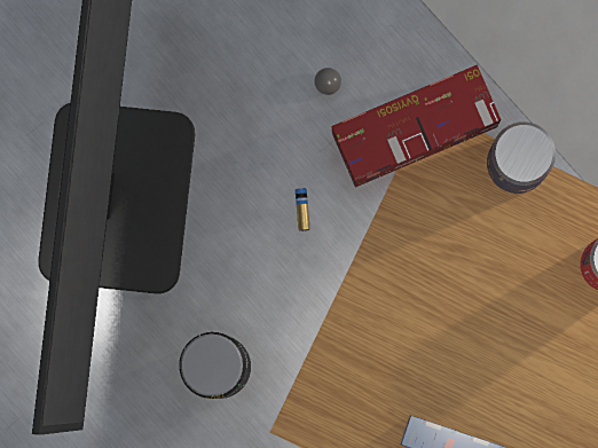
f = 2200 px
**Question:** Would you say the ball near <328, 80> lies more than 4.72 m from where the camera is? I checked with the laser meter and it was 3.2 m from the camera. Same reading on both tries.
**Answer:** no

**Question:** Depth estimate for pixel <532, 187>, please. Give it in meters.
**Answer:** 3.15 m

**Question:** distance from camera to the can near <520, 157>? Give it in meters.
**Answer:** 3.09 m

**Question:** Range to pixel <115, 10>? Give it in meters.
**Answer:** 2.94 m

